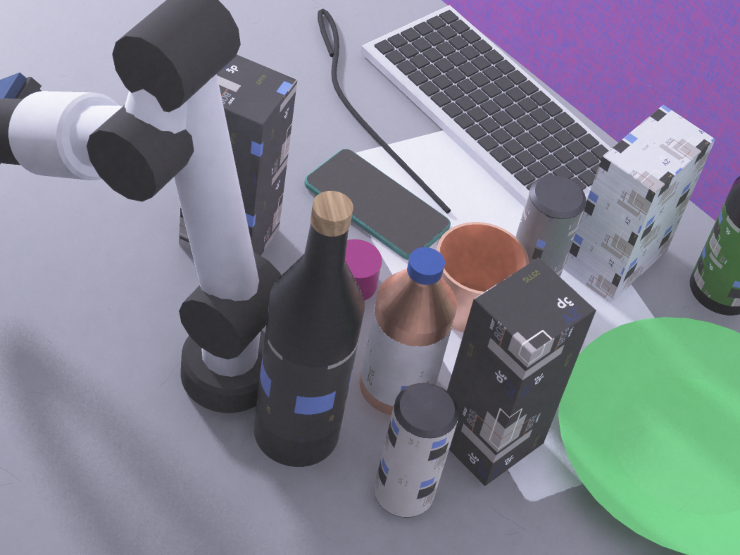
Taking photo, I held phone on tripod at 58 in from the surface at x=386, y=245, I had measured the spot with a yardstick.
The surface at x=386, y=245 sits 58 in from the camera.
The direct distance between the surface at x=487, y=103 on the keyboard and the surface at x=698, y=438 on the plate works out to 17 in.
